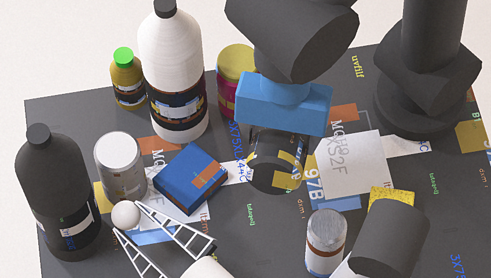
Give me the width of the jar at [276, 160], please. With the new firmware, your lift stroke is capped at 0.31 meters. 0.07 meters.
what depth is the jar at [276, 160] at 1.45 meters.
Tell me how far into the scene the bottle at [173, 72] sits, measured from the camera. 1.57 meters.
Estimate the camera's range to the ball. 1.51 meters.
